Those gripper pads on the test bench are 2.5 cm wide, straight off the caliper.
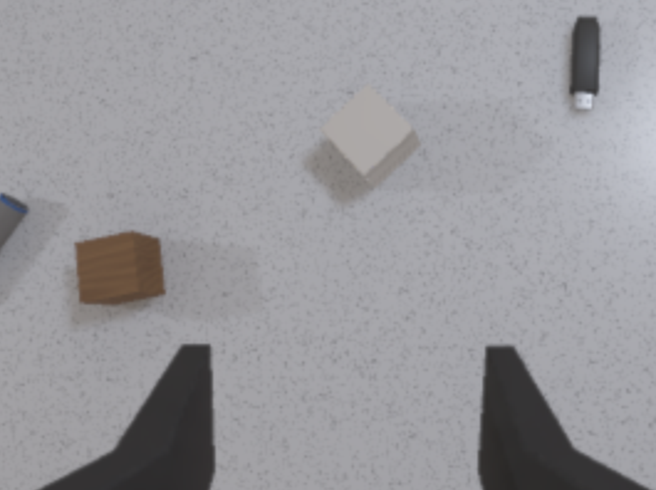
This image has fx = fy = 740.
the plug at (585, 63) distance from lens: 30 cm
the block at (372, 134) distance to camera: 30 cm
